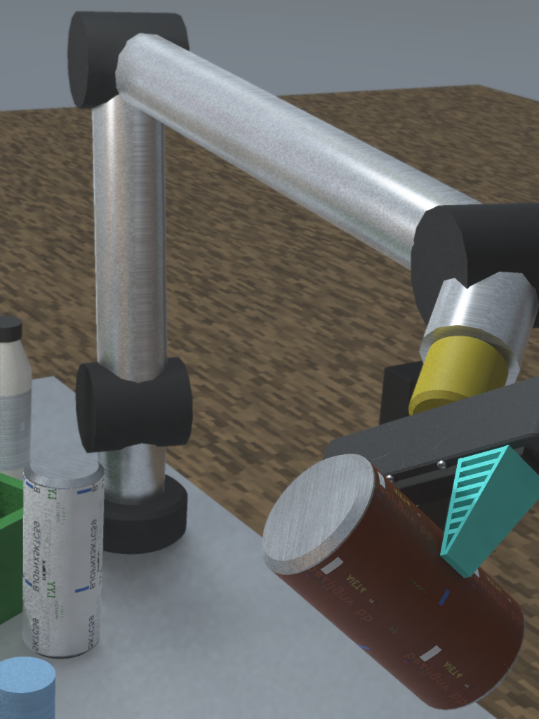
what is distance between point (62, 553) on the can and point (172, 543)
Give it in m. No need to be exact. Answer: 0.2 m
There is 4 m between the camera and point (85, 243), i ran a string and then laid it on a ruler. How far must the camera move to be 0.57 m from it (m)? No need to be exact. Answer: Going by the figure you gave, it's 3.43 m.
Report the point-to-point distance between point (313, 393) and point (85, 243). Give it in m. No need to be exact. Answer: 1.17 m
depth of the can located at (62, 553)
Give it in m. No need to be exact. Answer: The depth is 0.92 m.
